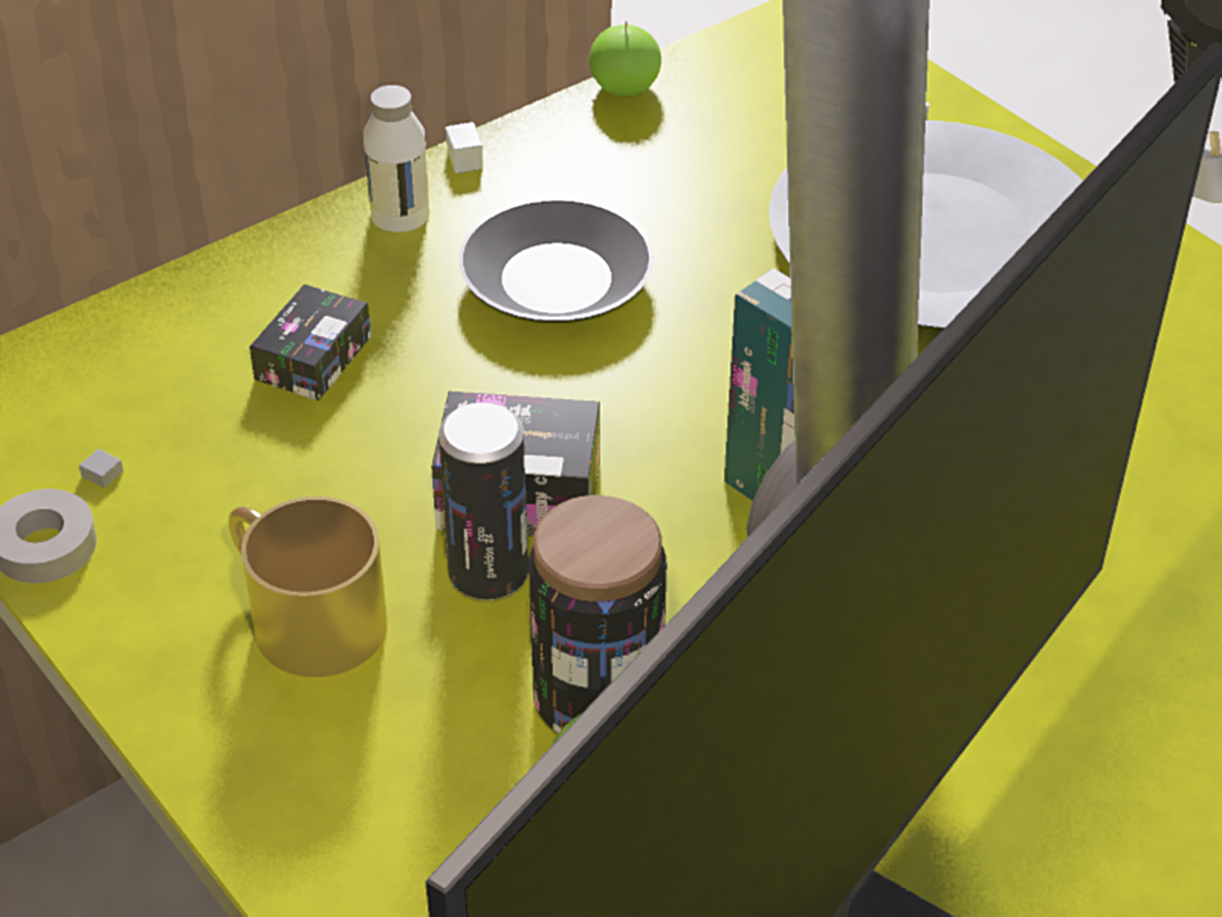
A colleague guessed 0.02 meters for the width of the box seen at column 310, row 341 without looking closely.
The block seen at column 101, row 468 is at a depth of 1.46 meters.
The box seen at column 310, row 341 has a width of 0.09 meters.
